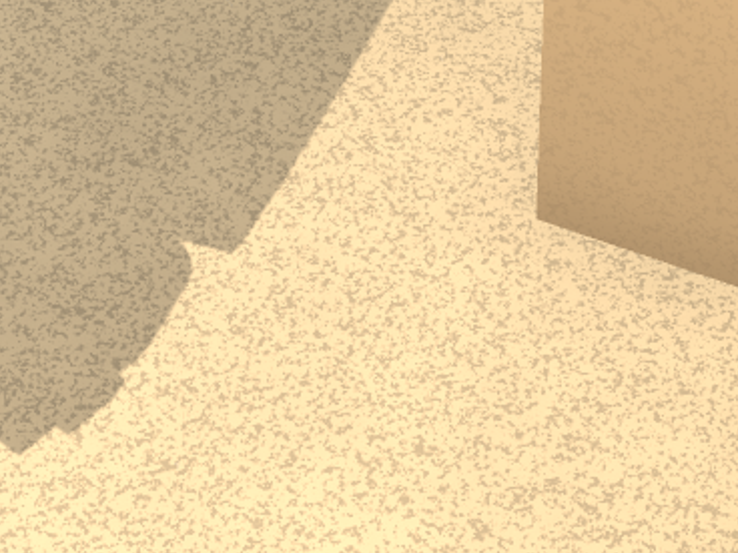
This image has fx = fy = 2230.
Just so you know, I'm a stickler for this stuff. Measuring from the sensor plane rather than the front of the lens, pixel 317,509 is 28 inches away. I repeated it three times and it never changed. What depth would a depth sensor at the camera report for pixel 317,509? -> 28 inches
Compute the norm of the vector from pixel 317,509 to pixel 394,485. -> 1 inch
